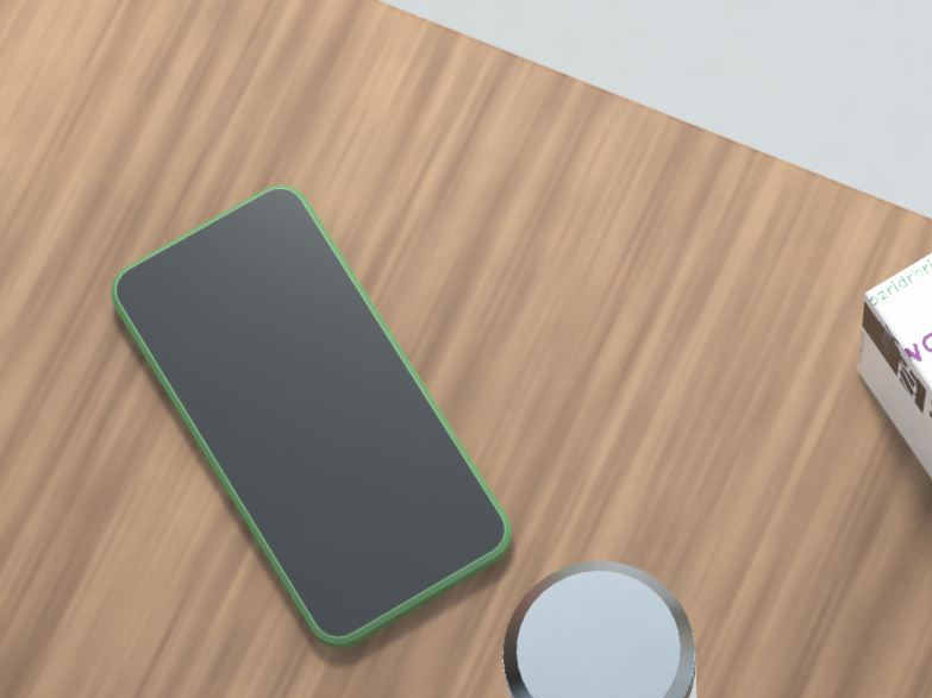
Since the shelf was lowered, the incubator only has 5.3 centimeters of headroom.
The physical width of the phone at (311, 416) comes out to 7 centimeters.
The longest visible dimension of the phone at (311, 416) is 14.6 centimeters.
